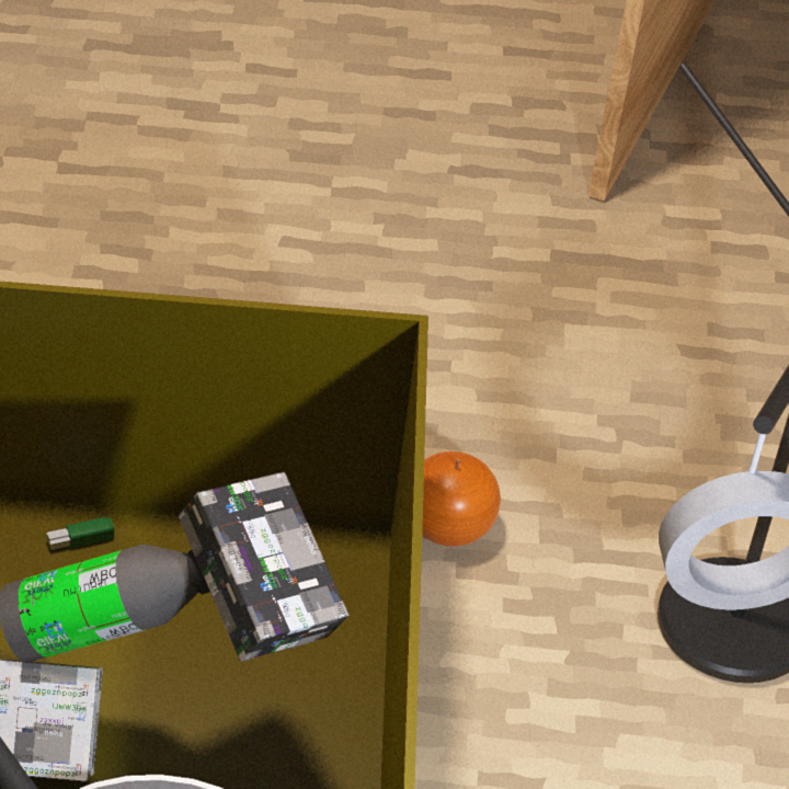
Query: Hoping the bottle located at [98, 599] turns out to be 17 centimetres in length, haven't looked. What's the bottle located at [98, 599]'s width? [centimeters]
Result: I'd put it at 5 centimetres.
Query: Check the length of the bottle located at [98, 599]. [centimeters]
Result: It measures roughly 14 centimetres.
